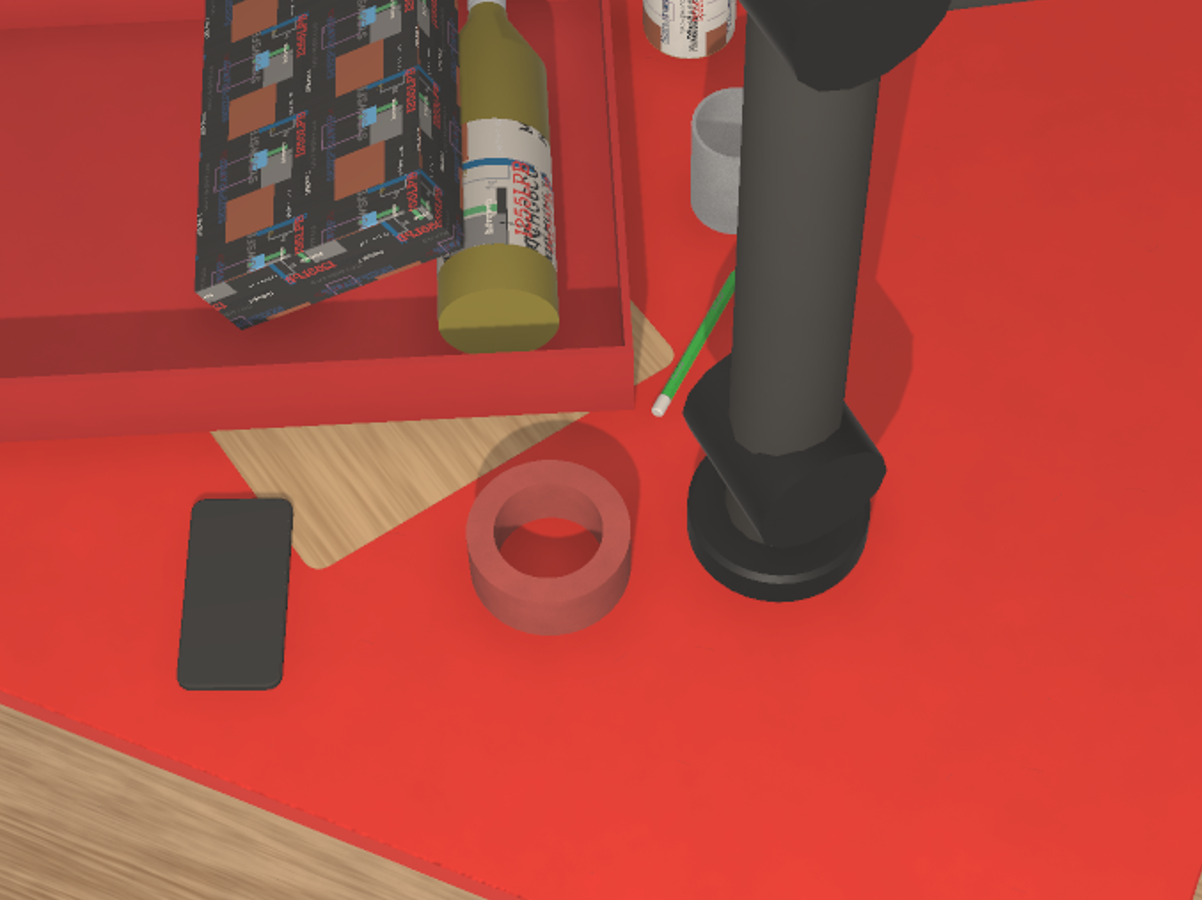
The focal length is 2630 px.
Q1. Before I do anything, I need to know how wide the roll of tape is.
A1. Approximately 0.11 meters.

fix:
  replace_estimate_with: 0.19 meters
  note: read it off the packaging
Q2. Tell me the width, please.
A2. 0.19 meters.

